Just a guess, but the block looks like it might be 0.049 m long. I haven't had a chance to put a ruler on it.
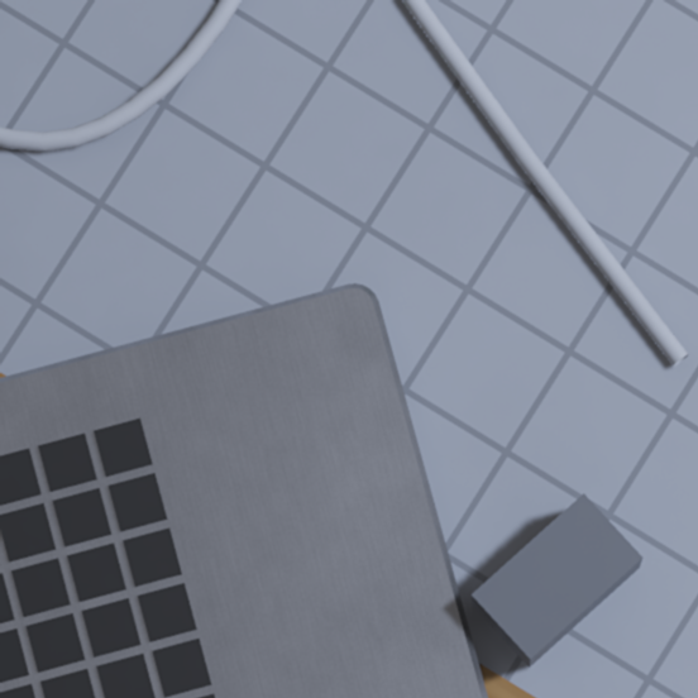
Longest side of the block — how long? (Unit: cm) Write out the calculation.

Depth ≈ 119.0 cm
Edge pixels: (498, 632), (615, 527)
Apparent size = √((615 − 498)² + (632 − 527)²) = 157 px
Focal length ≈ 3650 px
Real size = depth × apparent size / focal length = 119.0 × 157 / 3650 = 5.1 cm
